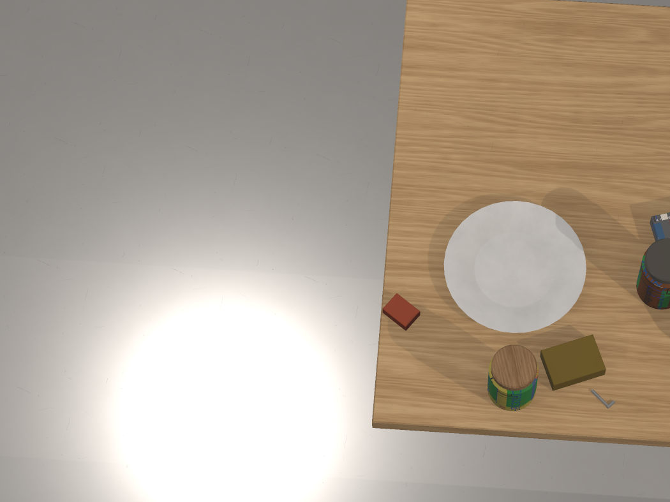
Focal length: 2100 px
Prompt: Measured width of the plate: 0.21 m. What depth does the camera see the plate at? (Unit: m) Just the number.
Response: 3.12

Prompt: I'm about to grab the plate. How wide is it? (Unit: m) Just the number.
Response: 0.21

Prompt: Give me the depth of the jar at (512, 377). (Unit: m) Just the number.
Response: 2.95

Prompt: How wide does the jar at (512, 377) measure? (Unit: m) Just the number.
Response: 0.07

